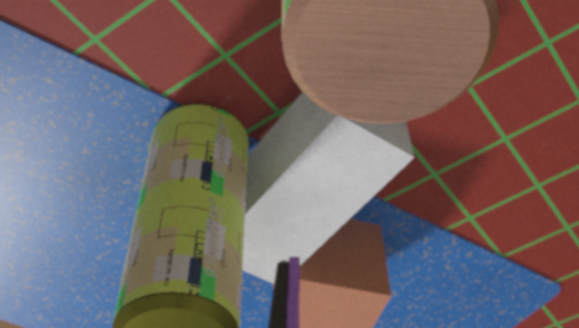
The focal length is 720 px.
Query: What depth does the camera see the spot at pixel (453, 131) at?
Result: 16.1 in
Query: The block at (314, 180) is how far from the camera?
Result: 14.4 in
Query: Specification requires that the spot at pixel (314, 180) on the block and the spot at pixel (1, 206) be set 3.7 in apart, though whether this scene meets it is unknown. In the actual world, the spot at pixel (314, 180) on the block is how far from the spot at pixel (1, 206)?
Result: 7.9 in
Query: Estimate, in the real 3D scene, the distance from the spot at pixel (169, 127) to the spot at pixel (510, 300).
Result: 11 in
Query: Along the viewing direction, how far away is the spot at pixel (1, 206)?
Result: 17.4 in
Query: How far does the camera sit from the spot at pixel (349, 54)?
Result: 9.6 in
